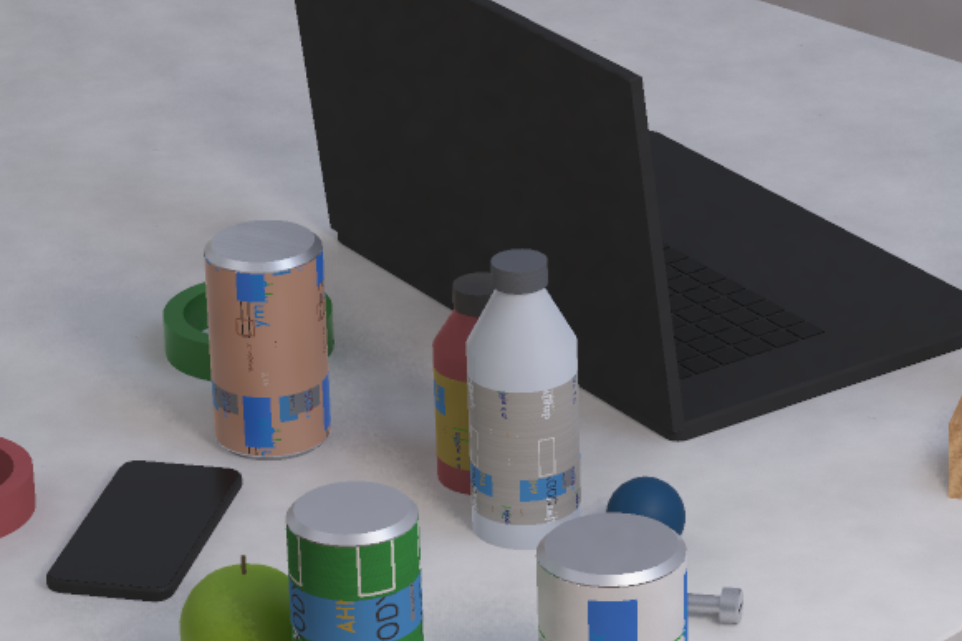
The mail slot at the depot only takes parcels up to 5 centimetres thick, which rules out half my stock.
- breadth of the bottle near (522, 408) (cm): 6
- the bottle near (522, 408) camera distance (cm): 264
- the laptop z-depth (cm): 277
